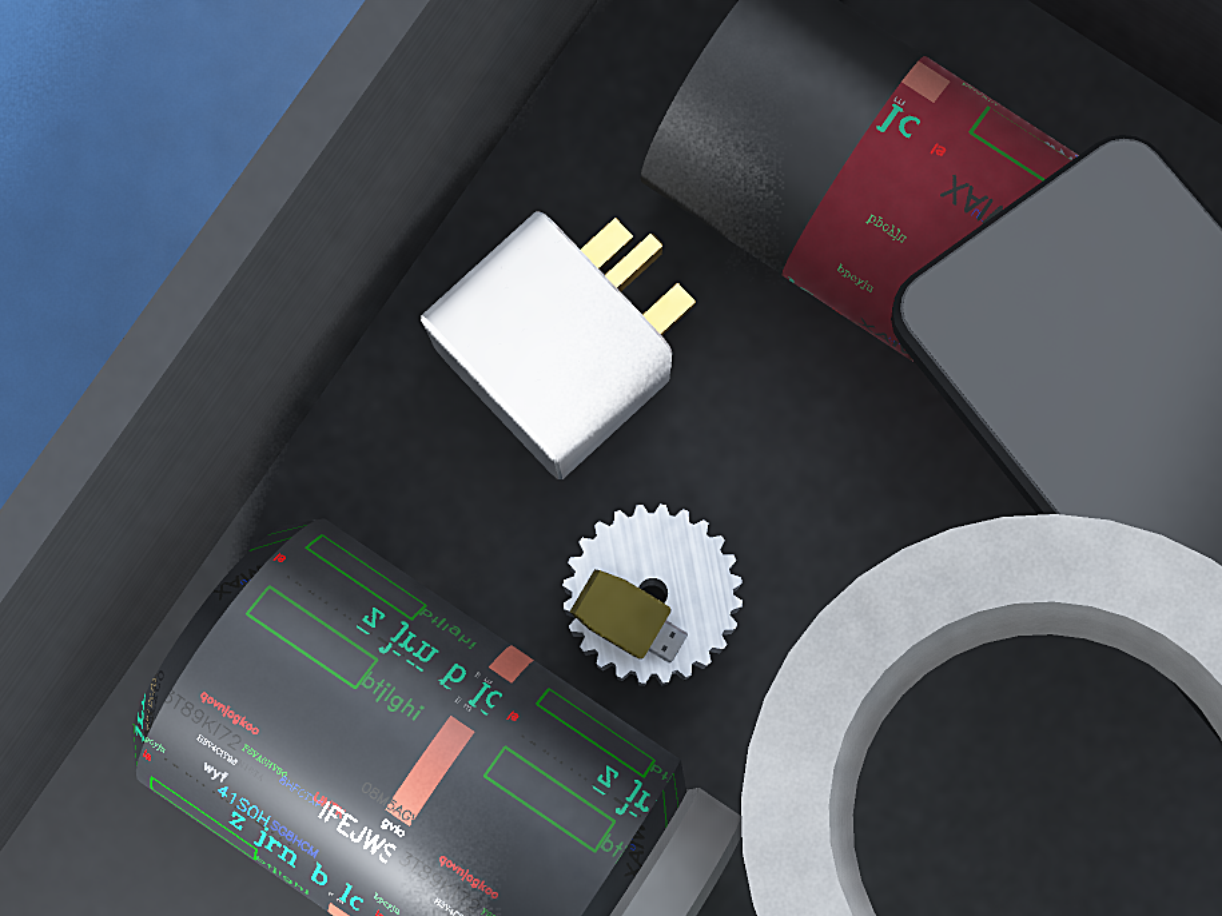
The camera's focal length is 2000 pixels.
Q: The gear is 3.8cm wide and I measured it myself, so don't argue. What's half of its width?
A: 1.9cm.
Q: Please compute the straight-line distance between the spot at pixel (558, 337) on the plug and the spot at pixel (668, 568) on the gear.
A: 6cm.
